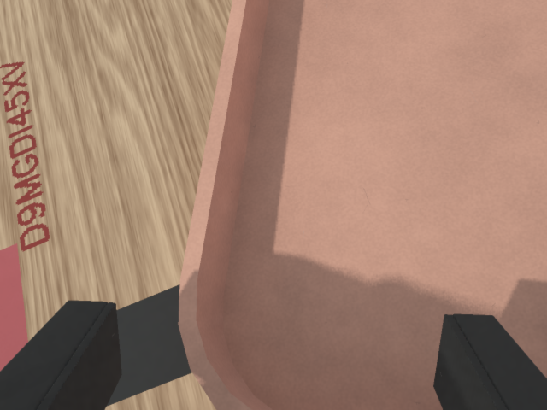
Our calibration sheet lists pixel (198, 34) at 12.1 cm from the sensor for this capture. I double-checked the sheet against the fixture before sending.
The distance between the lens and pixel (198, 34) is 12.1 cm.
